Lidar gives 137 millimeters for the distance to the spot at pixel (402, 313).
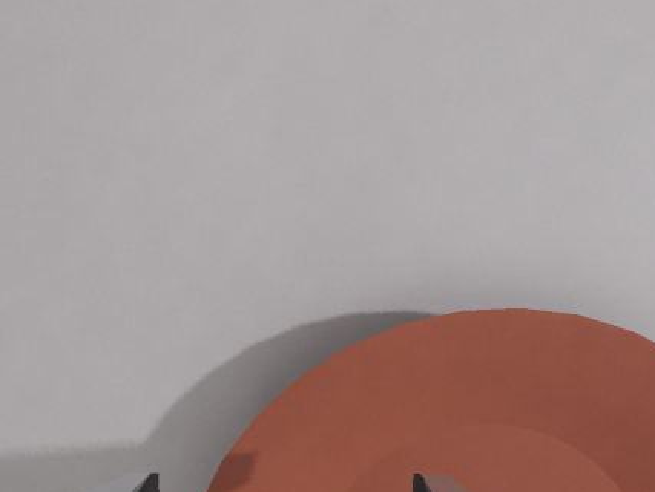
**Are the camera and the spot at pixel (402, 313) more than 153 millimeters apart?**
No

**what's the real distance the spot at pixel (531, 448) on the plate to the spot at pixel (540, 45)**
Approximately 115 millimeters

